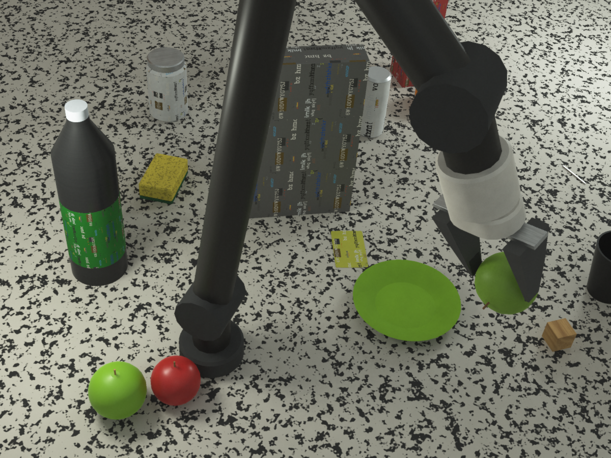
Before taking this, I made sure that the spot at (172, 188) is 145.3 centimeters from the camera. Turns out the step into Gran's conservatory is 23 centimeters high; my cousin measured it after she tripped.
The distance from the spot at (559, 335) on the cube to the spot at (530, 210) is 31.6 centimeters.
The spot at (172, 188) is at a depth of 145.3 centimeters.
